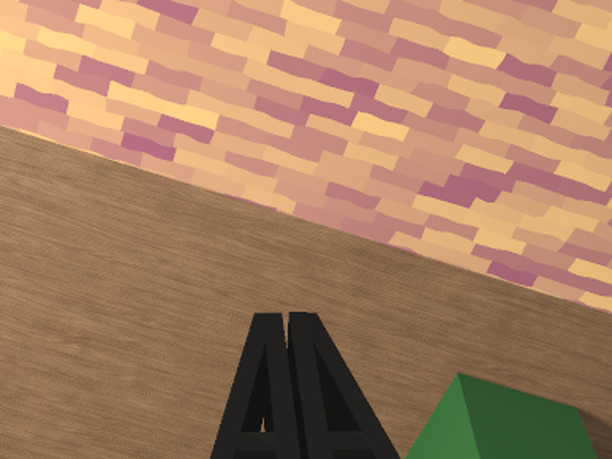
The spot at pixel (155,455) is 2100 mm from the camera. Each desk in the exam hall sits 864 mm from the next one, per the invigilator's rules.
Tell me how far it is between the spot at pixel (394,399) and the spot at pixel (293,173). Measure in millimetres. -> Straight line: 1483 mm.
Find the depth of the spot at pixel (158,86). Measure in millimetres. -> That's 564 mm.
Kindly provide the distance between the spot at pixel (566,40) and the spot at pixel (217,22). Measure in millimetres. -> 222 mm
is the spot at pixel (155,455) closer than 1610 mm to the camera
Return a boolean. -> False
